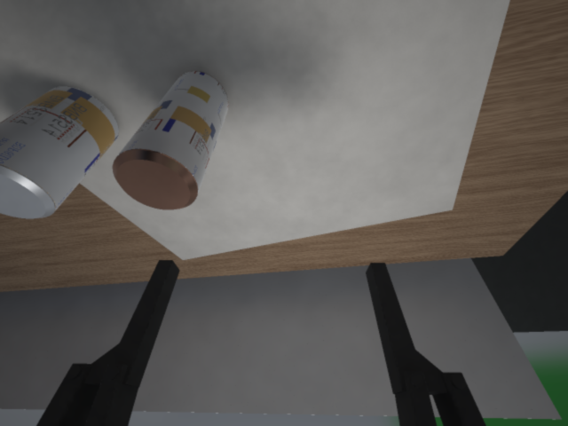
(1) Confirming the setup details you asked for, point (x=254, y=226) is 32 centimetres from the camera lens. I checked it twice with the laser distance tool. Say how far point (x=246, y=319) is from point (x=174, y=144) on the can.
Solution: 42.7 centimetres.
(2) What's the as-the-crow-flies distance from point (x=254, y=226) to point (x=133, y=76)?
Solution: 20 centimetres.
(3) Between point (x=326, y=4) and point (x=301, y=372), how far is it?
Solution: 46.6 centimetres.
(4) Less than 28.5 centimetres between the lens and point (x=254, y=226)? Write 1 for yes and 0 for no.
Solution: 0
